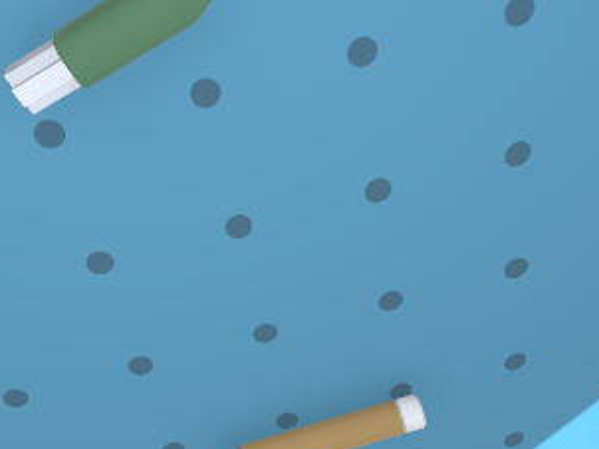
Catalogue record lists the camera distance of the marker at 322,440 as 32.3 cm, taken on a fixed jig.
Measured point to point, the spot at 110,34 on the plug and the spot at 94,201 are 6.6 cm apart.
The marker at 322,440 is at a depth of 32.3 cm.
